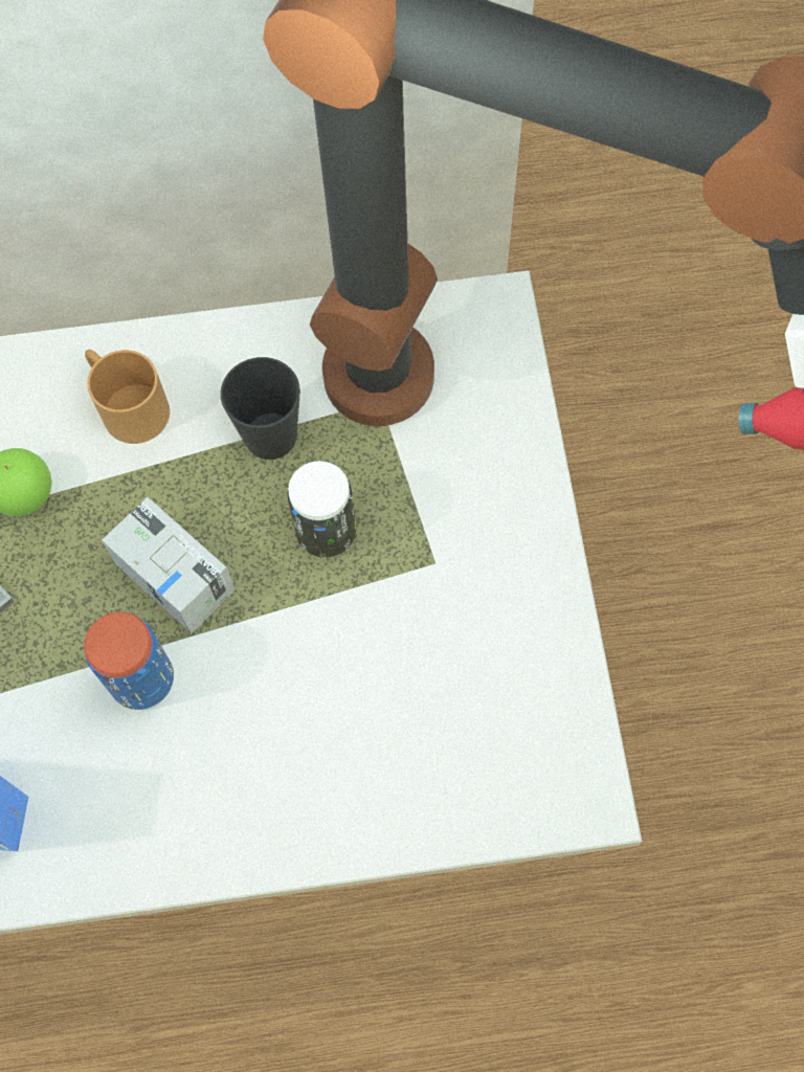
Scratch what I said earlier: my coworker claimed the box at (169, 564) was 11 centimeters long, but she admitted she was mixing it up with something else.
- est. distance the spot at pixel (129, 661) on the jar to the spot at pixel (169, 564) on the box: 14 centimeters
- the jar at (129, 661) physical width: 7 centimeters
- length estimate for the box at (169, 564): 14 centimeters
